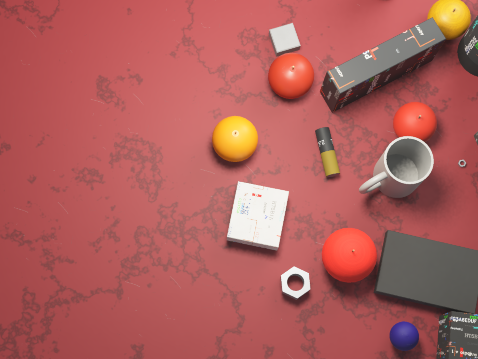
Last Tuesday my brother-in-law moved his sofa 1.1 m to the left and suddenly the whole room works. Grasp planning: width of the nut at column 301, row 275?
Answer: 0.05 m
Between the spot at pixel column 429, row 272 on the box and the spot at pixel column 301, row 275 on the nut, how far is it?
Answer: 0.18 m
